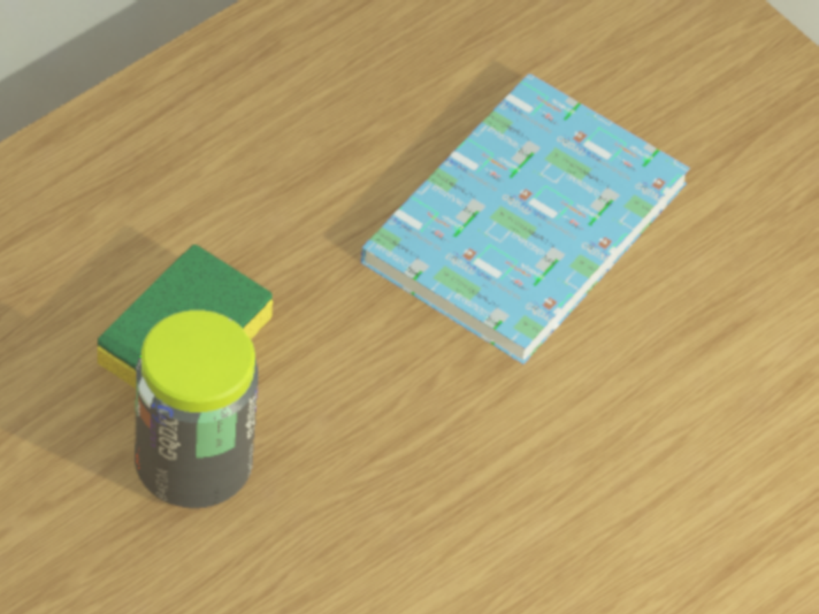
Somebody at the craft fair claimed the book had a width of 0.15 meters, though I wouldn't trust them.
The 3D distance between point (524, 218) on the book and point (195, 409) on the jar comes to 0.33 meters.
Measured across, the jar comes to 0.07 meters.
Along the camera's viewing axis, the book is 2.47 meters out.
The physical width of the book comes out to 0.14 meters.
